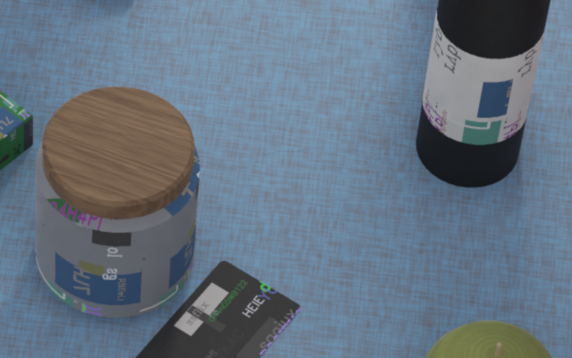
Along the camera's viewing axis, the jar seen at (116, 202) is 5.1 ft out.
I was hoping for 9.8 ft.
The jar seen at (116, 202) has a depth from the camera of 5.1 ft.
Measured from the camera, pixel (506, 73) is 5.4 ft away.
